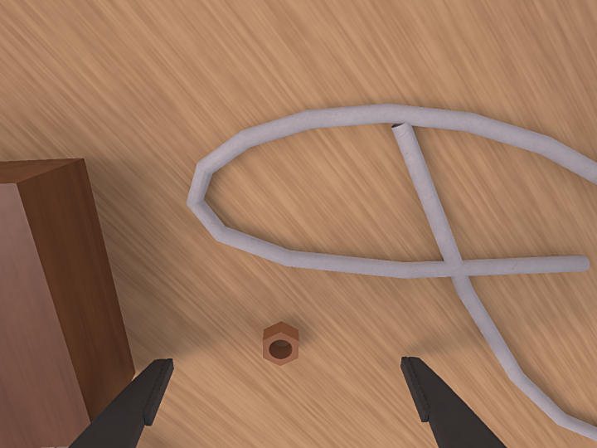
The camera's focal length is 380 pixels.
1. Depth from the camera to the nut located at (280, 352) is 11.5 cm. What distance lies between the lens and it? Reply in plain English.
Seen from the camera, the nut located at (280, 352) lies at a depth of 11.5 cm.
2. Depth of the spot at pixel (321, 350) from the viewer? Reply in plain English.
The depth at the spot at pixel (321, 350) is 11.8 cm.
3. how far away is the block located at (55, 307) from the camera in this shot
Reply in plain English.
The z-distance from the camera to the block located at (55, 307) is 8.2 cm.
